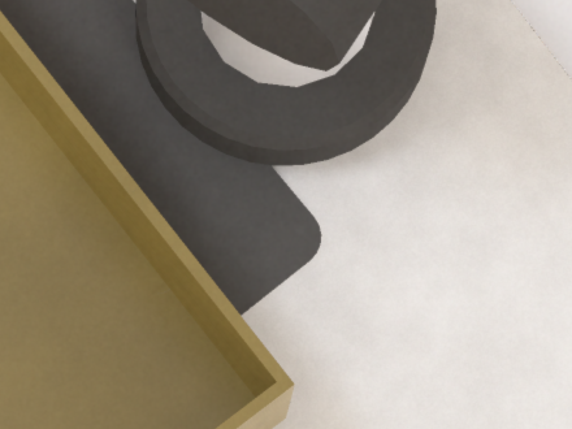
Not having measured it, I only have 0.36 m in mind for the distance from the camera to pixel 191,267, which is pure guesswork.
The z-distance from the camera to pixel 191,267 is 1.65 m.
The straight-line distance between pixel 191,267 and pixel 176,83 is 0.09 m.
